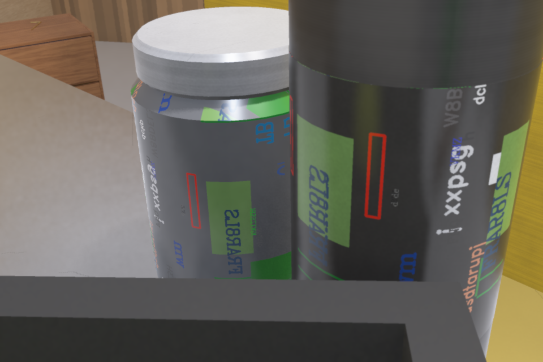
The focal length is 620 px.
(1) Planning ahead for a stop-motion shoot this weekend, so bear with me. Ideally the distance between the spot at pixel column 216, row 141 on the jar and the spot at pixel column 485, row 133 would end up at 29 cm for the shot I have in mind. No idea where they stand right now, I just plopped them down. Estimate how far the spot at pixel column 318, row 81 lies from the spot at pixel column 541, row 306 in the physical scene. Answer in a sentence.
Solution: I get 15.5 cm.
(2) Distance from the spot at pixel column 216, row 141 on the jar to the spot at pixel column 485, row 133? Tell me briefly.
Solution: About 9.1 cm.
